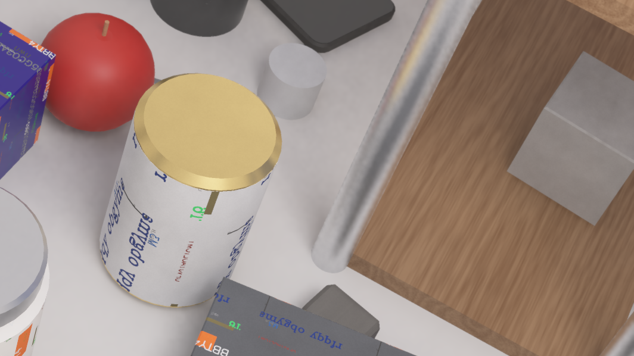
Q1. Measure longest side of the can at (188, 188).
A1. 12.5 centimeters

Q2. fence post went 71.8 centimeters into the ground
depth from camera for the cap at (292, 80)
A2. 90.6 centimeters

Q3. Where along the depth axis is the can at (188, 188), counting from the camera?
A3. 74.1 centimeters

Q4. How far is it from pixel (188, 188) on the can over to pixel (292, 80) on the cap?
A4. 18.3 centimeters

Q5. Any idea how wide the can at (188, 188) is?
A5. 7.2 centimeters

